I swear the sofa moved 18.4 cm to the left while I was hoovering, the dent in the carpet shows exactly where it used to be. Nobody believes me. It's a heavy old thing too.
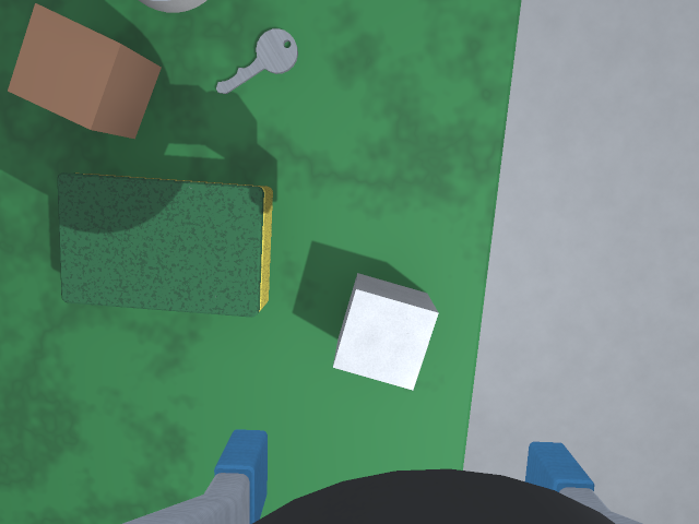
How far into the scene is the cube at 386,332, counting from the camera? about 21.9 cm
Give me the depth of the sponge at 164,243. about 22.8 cm
